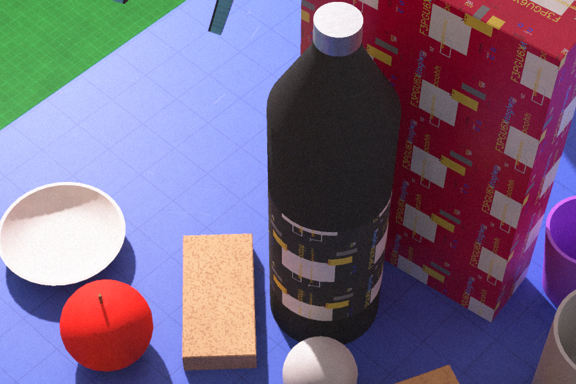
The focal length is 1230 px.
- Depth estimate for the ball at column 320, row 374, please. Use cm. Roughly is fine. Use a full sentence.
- Seen from the camera, the ball at column 320, row 374 lies at a depth of 90 cm.
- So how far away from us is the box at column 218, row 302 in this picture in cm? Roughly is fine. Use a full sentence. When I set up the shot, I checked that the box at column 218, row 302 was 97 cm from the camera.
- The distance between the lens and the box at column 218, row 302 is 97 cm.
